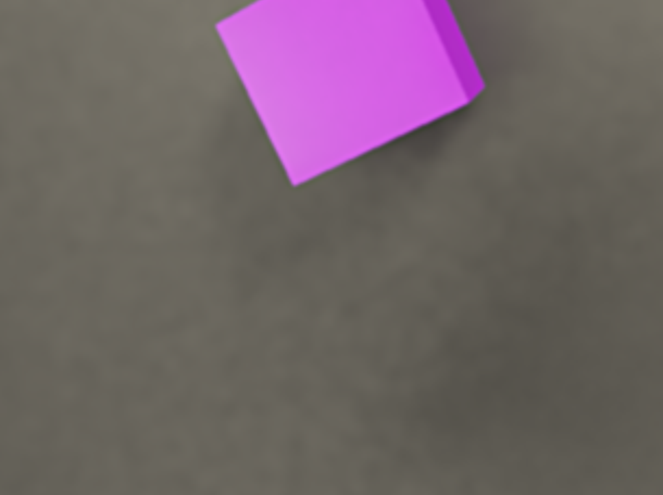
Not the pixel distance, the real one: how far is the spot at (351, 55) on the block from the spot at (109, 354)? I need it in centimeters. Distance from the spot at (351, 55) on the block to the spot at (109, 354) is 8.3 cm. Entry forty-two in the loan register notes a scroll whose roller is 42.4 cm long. 8.3
